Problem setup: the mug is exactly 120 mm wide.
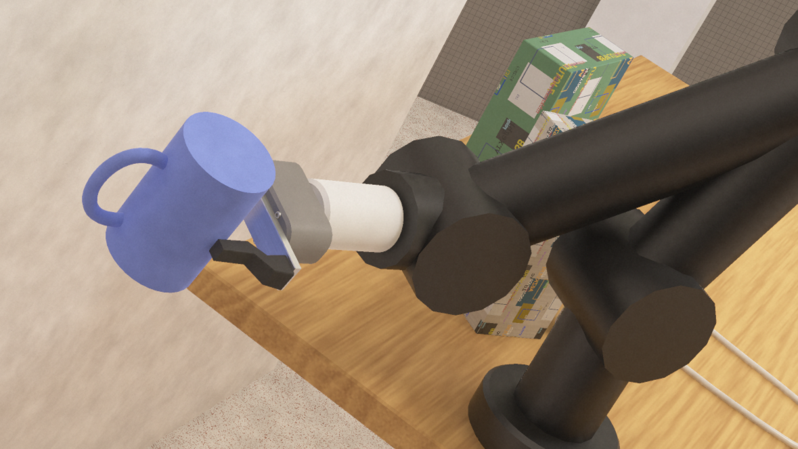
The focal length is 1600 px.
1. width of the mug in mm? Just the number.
120
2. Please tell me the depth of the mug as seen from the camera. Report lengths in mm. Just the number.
1008
